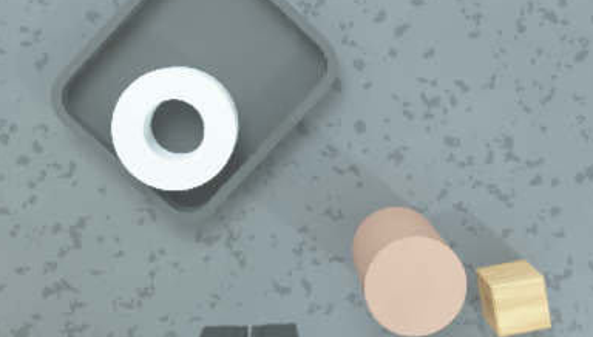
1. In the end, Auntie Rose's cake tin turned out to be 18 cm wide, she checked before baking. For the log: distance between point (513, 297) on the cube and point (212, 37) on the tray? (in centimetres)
21.1 cm
